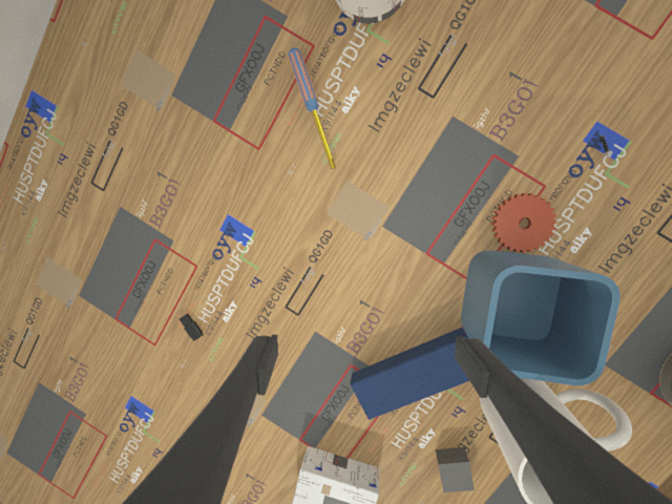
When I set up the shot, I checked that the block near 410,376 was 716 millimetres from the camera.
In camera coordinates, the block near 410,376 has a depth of 716 millimetres.
